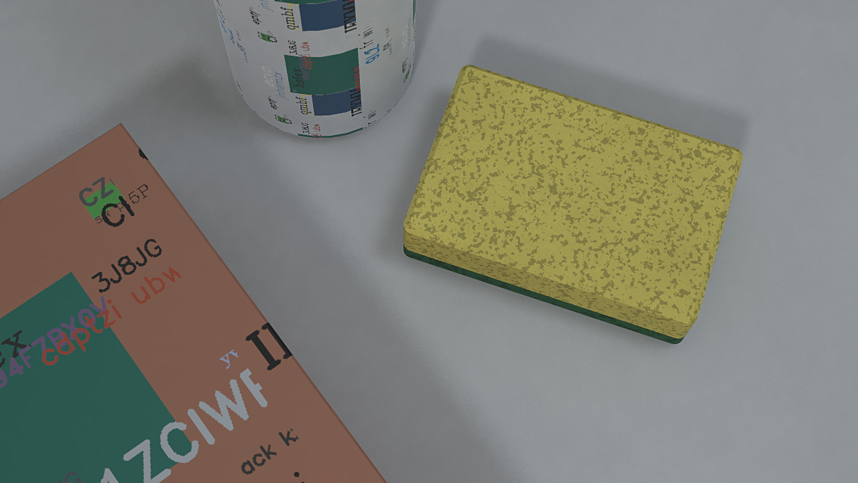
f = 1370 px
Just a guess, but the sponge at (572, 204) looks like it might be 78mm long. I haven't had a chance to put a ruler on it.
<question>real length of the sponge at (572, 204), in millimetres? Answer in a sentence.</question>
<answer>Along its longest axis, the sponge at (572, 204) measures 99mm.</answer>
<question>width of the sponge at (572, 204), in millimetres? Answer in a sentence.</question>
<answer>For the sponge at (572, 204), the width is 68mm.</answer>
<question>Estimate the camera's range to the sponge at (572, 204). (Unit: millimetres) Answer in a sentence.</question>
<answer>The depth of the sponge at (572, 204) is 450mm.</answer>
